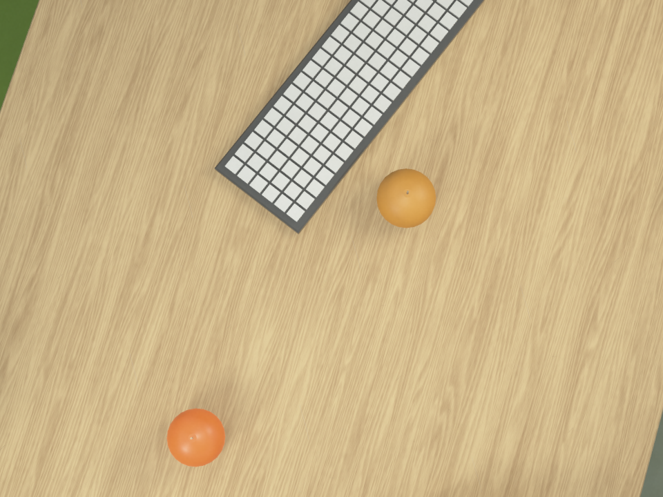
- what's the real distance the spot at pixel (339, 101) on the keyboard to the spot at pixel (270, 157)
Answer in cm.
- 11 cm.
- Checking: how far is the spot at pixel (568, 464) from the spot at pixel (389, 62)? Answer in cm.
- 53 cm.
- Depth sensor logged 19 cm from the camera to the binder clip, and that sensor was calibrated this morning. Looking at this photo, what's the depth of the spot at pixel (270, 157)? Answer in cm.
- 141 cm.
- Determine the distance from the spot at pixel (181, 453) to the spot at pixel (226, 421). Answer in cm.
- 8 cm.
